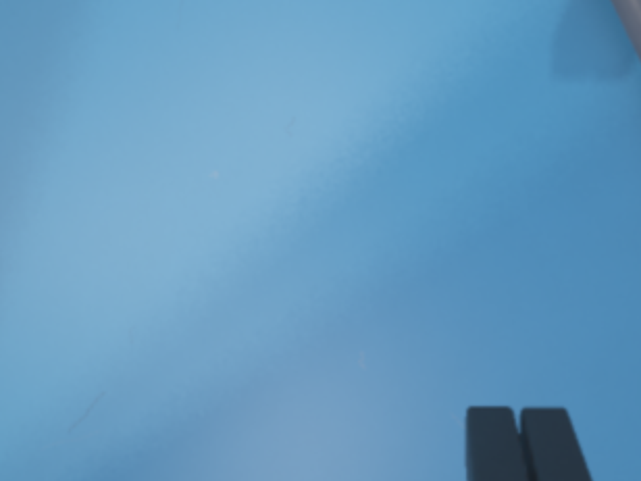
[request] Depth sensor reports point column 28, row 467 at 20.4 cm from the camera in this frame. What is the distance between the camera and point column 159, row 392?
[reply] 19.1 cm
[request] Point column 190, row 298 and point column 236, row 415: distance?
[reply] 3.1 cm
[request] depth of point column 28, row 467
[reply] 20.4 cm
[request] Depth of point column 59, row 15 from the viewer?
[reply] 16.5 cm
